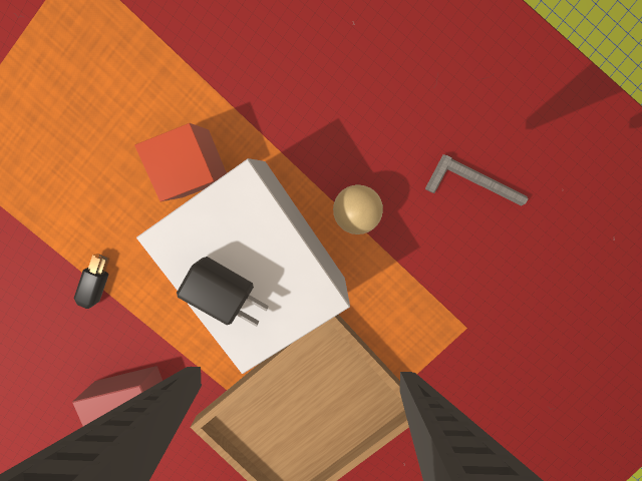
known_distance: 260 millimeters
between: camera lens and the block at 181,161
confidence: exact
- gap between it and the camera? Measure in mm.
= 260
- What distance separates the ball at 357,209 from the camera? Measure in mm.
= 270
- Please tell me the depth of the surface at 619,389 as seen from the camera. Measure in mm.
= 340
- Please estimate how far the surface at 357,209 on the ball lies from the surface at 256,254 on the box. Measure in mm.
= 82
